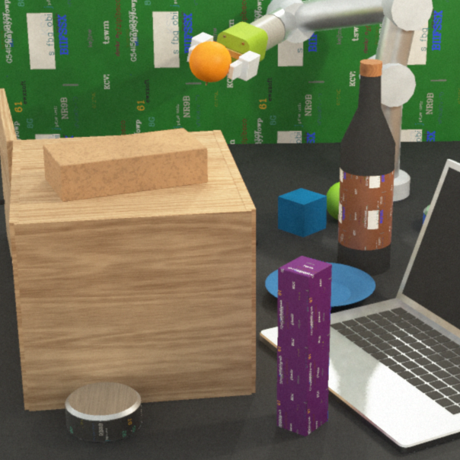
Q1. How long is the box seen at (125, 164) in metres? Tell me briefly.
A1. Looks like 0.19m.

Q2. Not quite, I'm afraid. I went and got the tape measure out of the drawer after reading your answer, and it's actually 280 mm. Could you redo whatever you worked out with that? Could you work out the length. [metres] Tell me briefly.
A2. 0.28m, going by the figure you gave.

